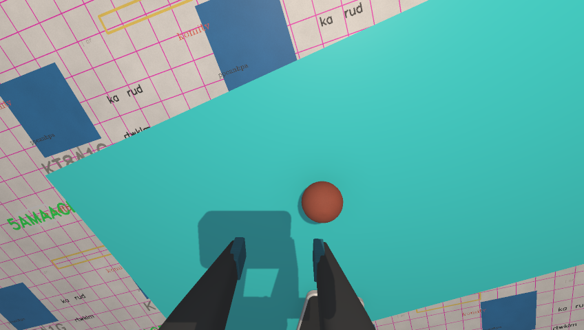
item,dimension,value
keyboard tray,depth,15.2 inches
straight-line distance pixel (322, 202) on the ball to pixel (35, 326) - 17.1 inches
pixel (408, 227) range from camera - 10.6 inches
